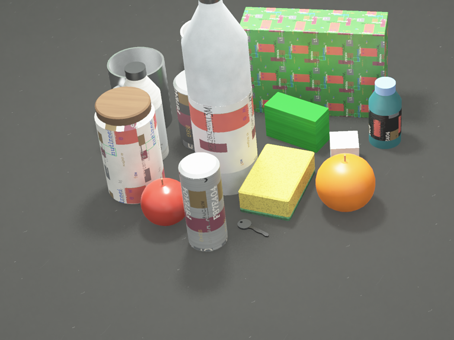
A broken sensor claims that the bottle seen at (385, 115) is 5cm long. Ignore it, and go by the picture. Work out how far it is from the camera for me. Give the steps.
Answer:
Actual size ~ 11.0 cm
Endpoints: (385, 77), (385, 148)
Size in pixels = 148 - 77 = 71 px
Focal length ~ 1110 px
Depth = focal length * actual size / size in pixels = 1110 * 11.0 / 71 = 172.0 cm
